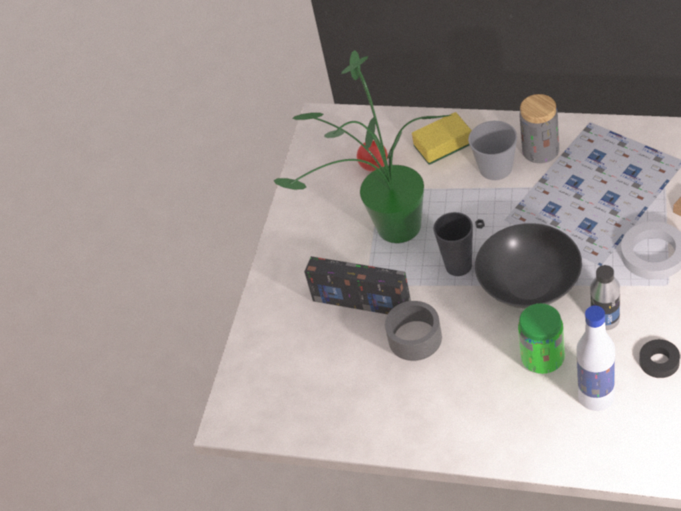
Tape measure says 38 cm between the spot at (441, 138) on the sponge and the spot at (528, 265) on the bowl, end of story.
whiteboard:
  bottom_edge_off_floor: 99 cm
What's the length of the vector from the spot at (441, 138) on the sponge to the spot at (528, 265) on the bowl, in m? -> Based on your figure, 0.38 meters.
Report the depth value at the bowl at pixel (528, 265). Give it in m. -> 2.64 meters.
